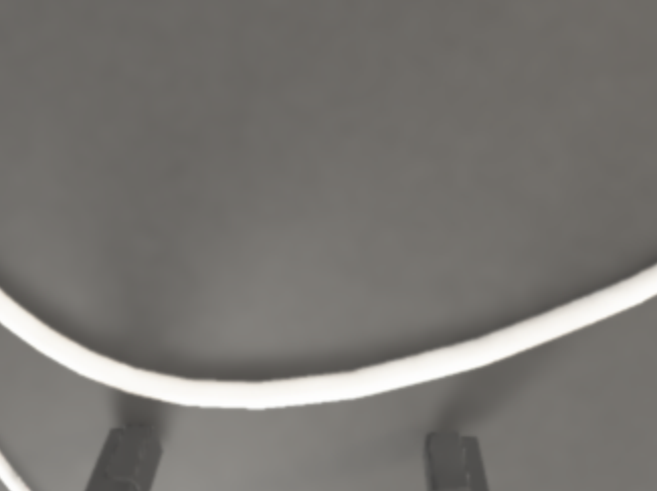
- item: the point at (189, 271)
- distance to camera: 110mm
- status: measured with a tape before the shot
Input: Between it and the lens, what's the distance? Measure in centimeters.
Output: 11 centimetres
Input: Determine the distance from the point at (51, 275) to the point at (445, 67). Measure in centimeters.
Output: ~10.6 centimetres
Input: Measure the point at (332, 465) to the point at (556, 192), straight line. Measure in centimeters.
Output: ~10.7 centimetres
